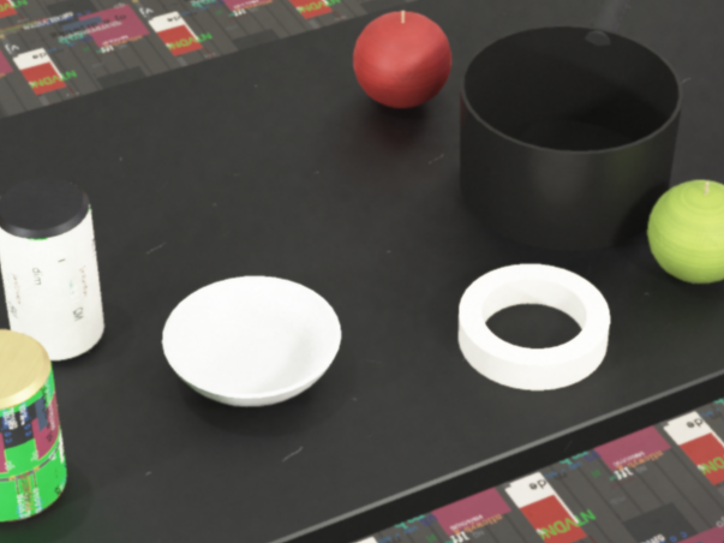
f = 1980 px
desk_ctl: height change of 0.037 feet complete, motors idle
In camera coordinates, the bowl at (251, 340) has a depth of 5 feet.
